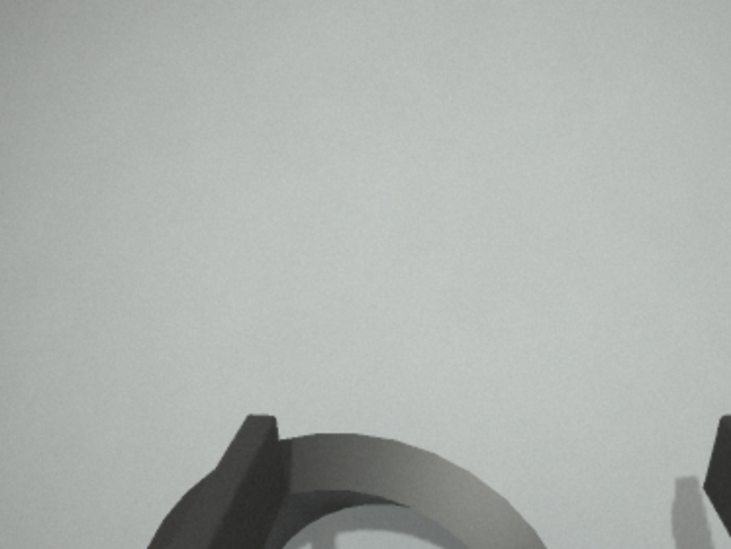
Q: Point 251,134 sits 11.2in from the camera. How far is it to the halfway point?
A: 5.6in
